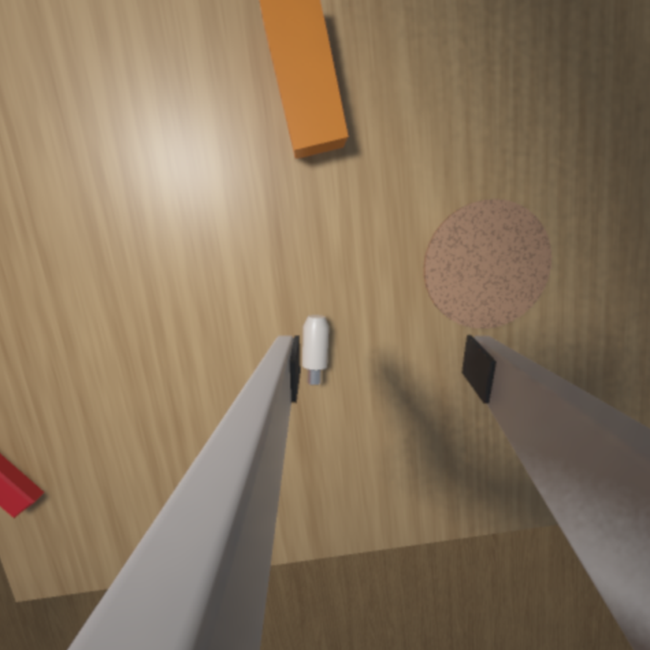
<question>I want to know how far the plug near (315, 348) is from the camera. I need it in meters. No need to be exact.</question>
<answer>Depth: 0.24m.</answer>
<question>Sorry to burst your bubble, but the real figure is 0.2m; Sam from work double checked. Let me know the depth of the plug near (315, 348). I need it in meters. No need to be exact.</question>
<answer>Depth: 0.2m.</answer>
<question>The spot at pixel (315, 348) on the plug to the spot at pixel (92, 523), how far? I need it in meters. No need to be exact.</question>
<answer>0.19m</answer>
